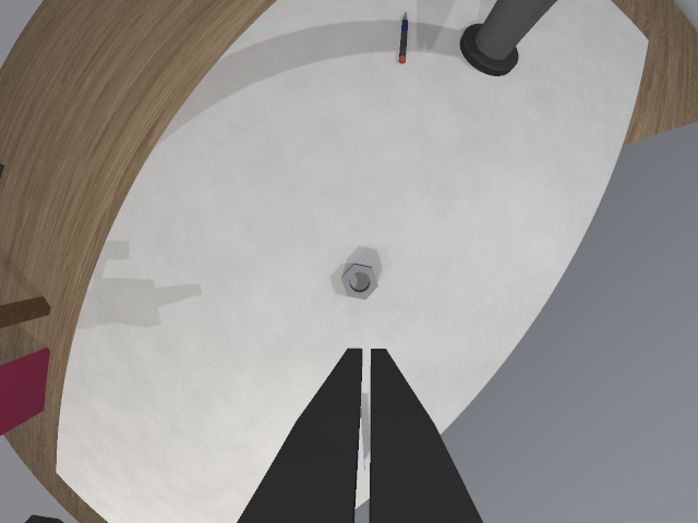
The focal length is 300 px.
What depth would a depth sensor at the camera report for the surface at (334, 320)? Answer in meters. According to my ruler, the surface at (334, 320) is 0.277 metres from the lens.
0.277
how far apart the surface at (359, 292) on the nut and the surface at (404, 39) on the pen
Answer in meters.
0.257
